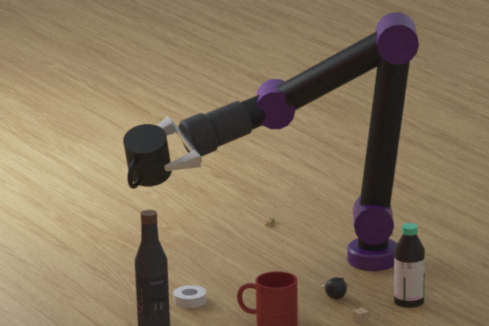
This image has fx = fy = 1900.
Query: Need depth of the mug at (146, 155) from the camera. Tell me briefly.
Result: Around 3.6 metres.
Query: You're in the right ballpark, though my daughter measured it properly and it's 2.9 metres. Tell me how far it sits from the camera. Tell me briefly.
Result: Depth: 2.9 metres.
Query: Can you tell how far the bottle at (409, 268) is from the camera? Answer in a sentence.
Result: It's 2.8 metres away.
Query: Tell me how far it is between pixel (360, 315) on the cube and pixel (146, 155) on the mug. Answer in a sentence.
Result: I get 0.4 metres.
